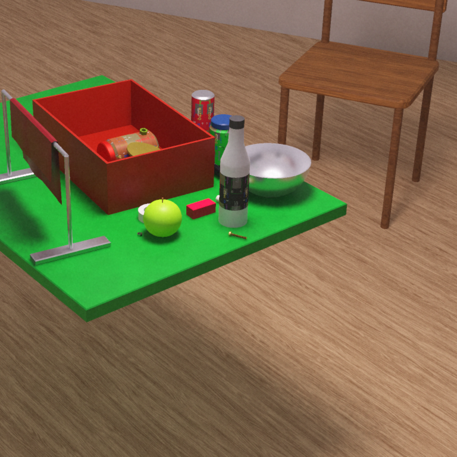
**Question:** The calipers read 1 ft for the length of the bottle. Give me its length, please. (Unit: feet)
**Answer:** 1 ft

